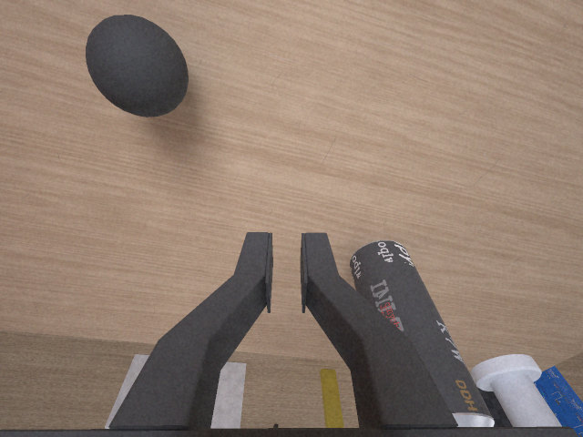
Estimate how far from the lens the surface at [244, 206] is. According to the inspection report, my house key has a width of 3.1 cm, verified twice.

About 21 cm from the camera.

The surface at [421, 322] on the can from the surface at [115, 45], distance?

About 22 cm.

